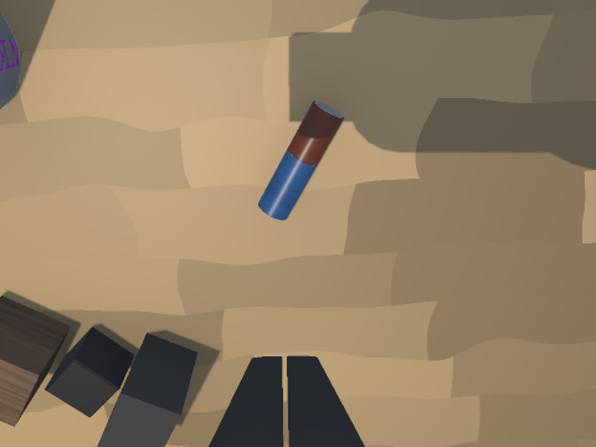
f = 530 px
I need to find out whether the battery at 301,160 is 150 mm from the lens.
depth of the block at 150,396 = 233 mm
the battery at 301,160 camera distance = 211 mm
